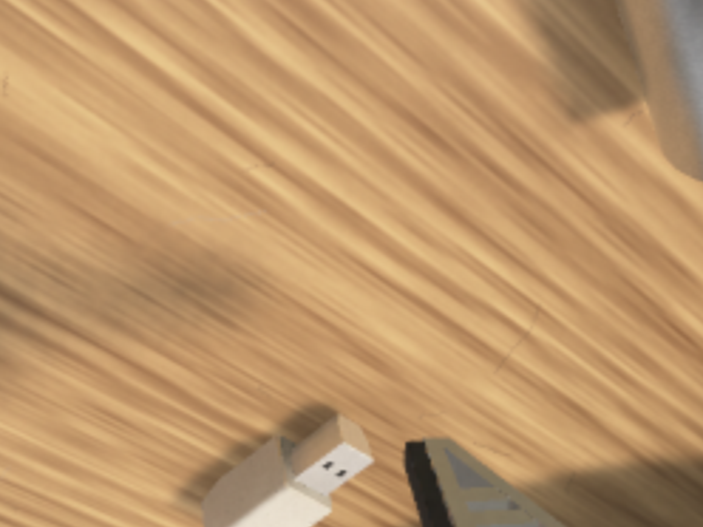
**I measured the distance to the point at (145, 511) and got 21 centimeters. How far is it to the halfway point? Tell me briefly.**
That would be 10.5 centimeters.

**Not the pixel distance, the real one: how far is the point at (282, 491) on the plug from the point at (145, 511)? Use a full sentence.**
The Euclidean distance from the point at (282, 491) on the plug to the point at (145, 511) measures 3.8 centimeters.

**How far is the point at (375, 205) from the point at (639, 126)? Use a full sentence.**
The distance from the point at (375, 205) to the point at (639, 126) is 4.7 centimeters.

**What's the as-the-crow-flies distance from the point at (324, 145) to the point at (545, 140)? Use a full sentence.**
The 3D distance between the point at (324, 145) and the point at (545, 140) comes to 3.9 centimeters.

